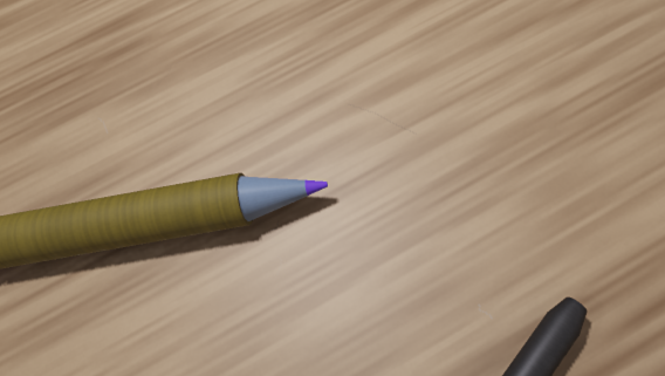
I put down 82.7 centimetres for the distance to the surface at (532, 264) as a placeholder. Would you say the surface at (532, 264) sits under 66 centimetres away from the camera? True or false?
true
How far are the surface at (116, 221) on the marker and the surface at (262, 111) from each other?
6.3 centimetres
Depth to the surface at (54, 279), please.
20.5 centimetres
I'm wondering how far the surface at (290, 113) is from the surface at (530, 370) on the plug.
11.8 centimetres
